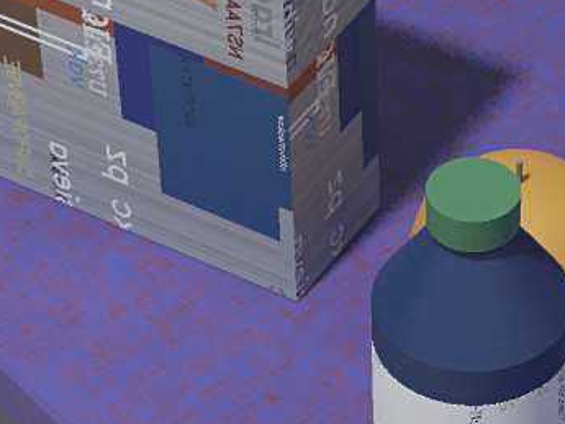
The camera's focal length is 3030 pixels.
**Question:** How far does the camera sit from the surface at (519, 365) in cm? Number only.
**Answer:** 95.8

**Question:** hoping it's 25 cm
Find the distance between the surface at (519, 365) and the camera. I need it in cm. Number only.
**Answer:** 95.8

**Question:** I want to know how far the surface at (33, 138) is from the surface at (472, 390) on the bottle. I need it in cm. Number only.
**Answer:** 27

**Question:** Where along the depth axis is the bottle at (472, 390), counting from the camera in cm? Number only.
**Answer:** 96.2

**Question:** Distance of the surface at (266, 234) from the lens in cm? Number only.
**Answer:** 112.1

